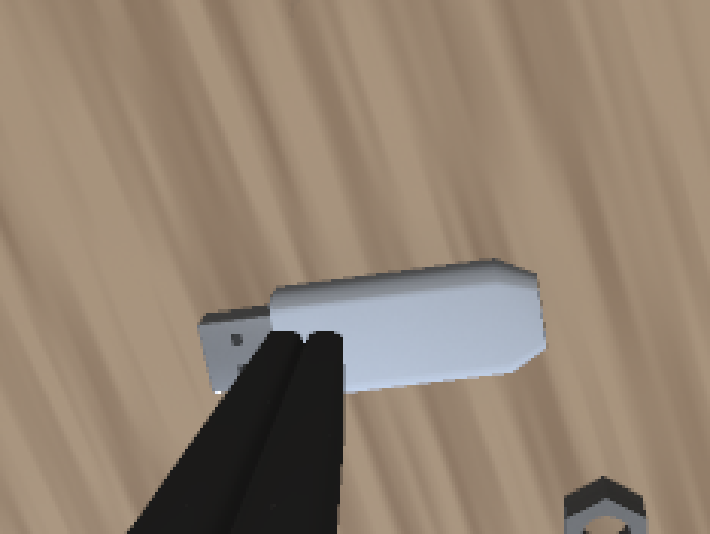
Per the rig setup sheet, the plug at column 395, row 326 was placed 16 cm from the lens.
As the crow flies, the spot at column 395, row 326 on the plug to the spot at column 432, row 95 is 3.3 cm.
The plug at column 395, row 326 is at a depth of 16 cm.
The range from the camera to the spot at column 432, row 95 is 15.4 cm.
